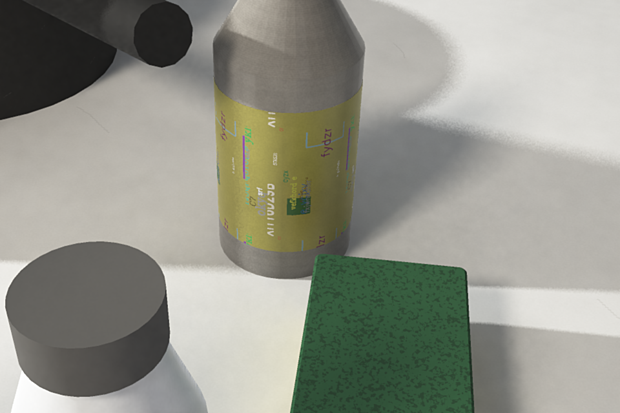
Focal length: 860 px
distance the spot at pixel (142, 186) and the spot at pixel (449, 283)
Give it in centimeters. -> 16.8 centimetres
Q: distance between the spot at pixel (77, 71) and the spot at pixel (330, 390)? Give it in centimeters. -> 27.6 centimetres
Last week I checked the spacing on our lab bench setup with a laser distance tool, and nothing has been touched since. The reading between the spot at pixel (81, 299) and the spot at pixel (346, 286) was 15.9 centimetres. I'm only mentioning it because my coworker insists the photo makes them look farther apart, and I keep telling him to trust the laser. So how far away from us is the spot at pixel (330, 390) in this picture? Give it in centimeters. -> 27.2 centimetres
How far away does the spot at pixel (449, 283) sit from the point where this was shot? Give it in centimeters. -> 31.4 centimetres
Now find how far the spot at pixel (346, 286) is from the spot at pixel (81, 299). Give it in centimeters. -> 15.9 centimetres
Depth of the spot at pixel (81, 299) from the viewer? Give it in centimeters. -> 16.3 centimetres
